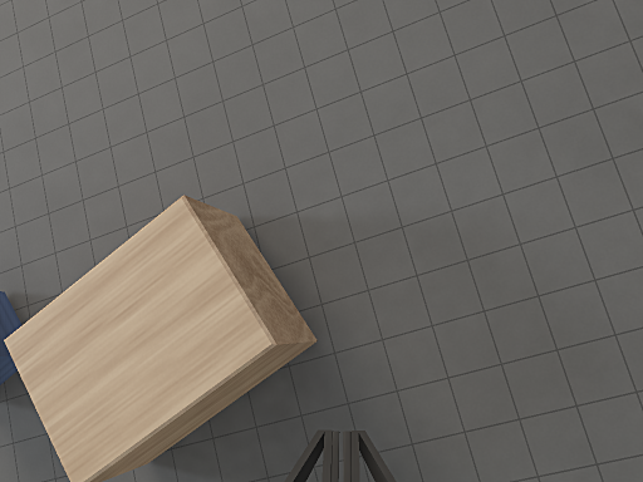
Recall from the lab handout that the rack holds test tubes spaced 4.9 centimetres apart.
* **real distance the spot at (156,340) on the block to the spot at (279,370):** 4.2 centimetres
